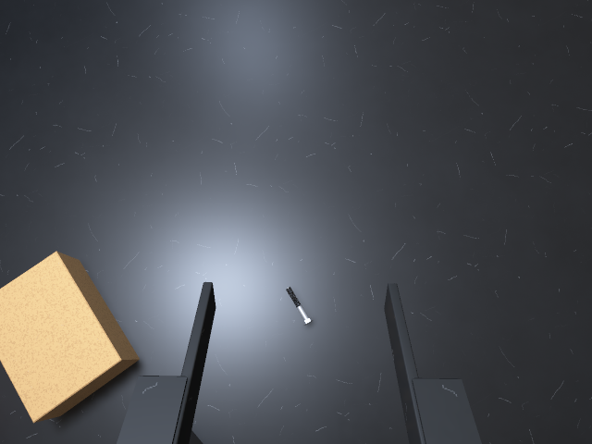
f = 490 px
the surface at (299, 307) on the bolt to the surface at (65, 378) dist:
18.8 cm
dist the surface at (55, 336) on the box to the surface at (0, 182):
17.3 cm
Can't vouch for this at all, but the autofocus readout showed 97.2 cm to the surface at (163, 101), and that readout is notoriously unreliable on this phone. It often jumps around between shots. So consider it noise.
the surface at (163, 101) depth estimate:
47.2 cm
